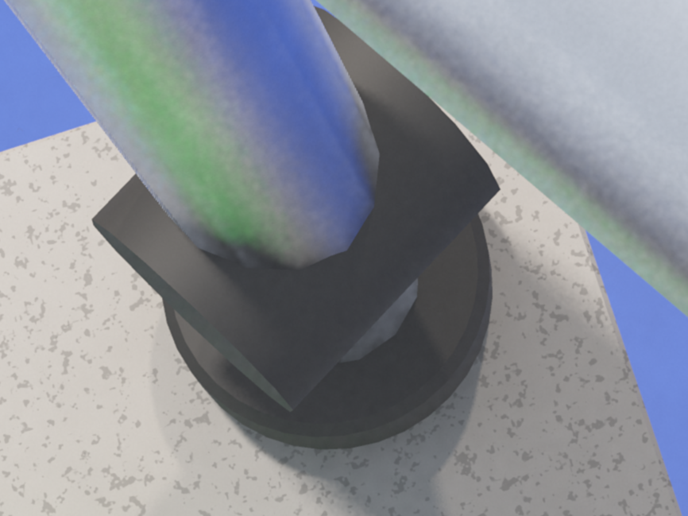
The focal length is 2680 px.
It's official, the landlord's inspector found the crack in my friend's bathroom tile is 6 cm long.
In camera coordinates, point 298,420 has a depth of 94 cm.
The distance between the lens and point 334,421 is 94 cm.
